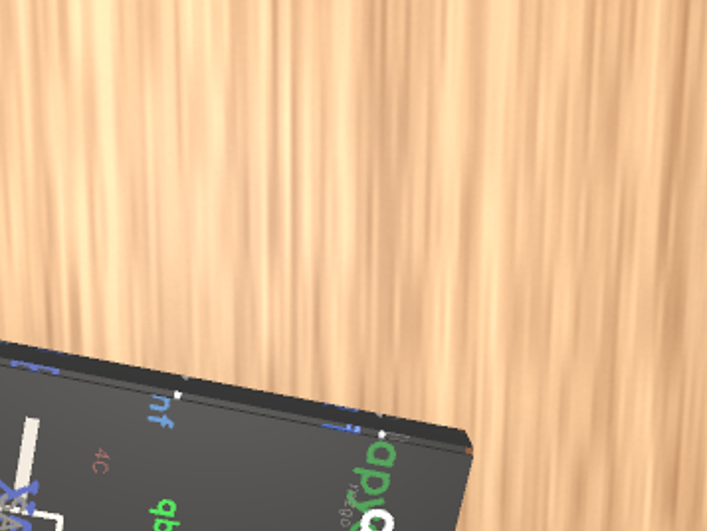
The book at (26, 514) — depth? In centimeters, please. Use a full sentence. The distance from the camera to the book at (26, 514) is 14.7 centimeters.
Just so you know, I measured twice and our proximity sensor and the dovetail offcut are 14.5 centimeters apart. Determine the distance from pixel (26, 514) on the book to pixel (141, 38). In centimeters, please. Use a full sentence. From pixel (26, 514) on the book to pixel (141, 38) it is 7.8 centimeters.
